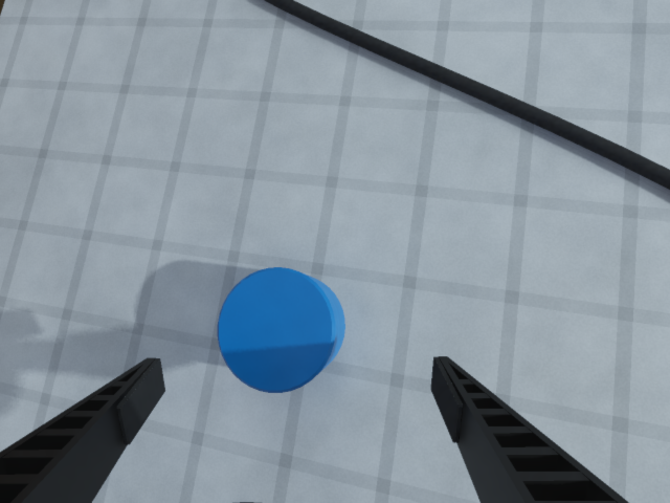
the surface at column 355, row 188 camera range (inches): 7
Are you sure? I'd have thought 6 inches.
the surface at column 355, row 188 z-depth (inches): 7
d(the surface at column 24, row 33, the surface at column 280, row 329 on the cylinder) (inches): 10
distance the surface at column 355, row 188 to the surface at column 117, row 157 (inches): 5
